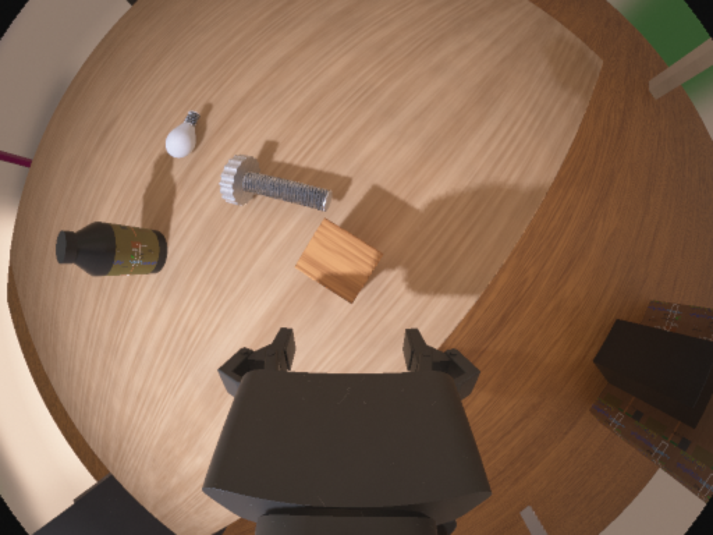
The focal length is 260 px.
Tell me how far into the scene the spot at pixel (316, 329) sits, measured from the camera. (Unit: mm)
243mm
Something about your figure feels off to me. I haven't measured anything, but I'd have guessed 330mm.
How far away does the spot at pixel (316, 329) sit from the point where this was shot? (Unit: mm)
243mm
